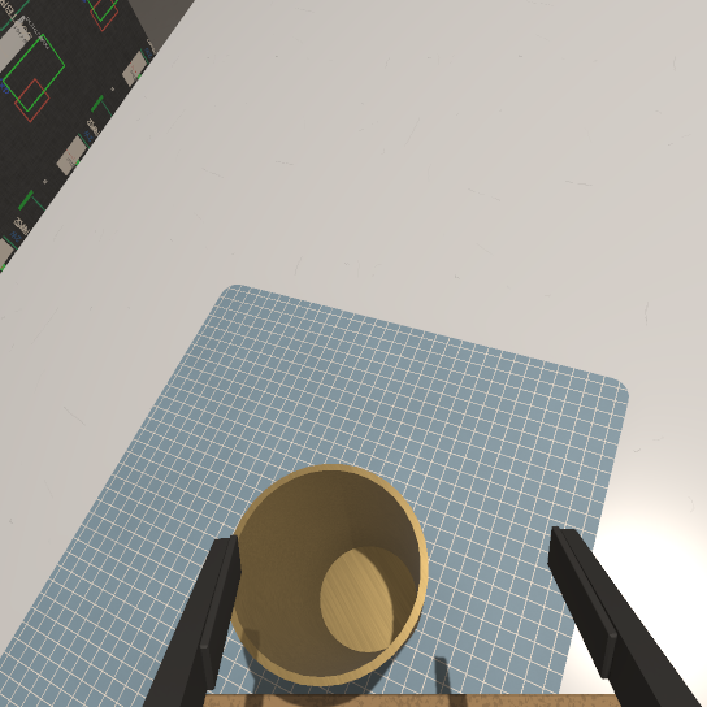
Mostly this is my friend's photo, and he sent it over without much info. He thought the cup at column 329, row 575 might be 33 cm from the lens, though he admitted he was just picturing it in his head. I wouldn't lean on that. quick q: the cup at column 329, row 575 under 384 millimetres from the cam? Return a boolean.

true

